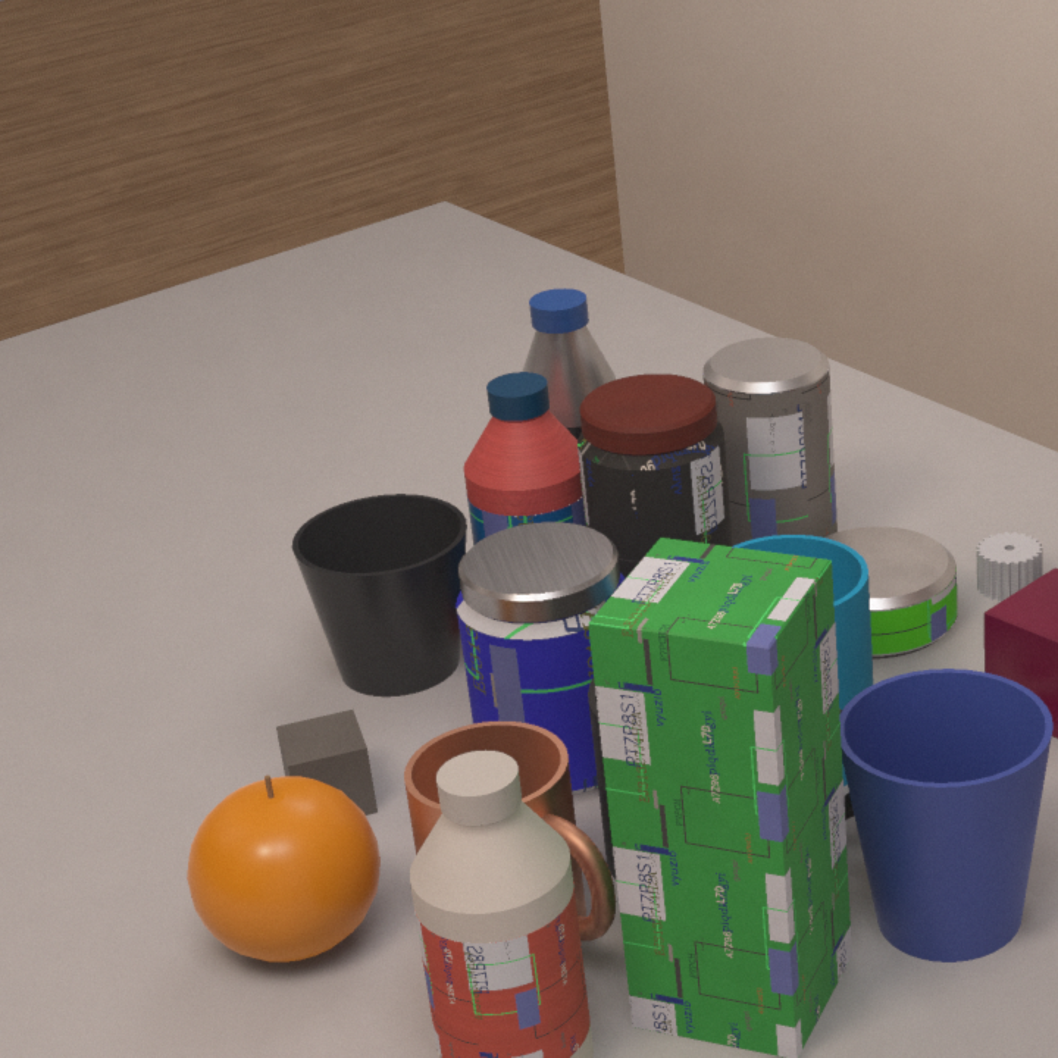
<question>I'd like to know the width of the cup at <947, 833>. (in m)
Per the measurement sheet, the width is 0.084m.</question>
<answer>0.084m wide.</answer>
